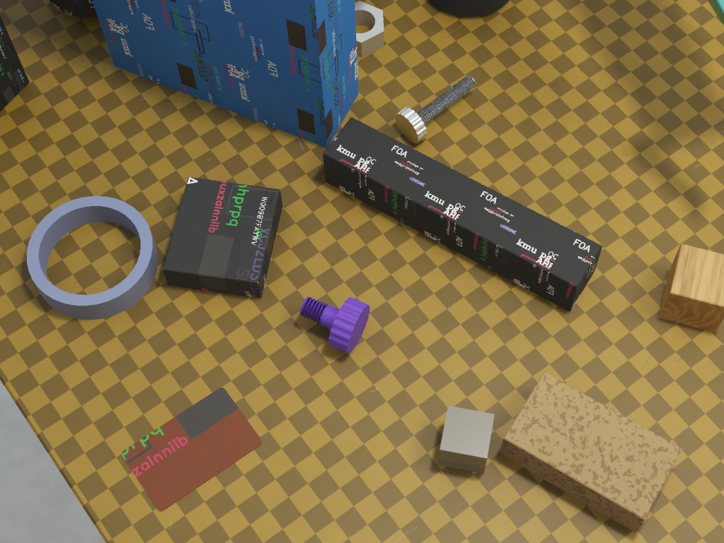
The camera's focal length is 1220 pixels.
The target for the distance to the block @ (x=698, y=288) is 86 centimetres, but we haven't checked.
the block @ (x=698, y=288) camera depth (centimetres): 86.9
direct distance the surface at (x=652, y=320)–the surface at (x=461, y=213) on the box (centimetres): 16.4
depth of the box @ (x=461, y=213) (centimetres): 90.3
